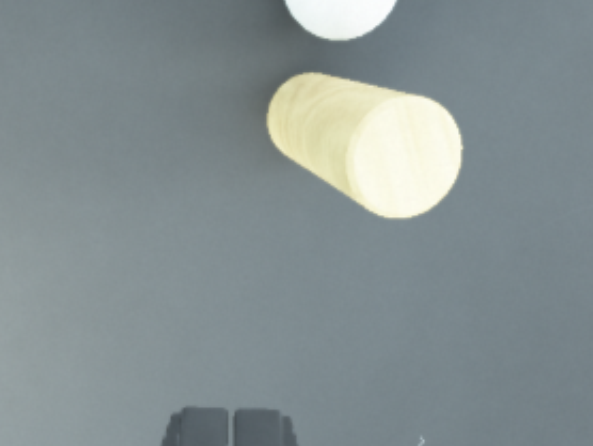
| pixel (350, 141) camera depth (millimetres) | 155 |
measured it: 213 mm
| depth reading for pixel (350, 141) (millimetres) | 213 |
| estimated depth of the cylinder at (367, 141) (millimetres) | 213 |
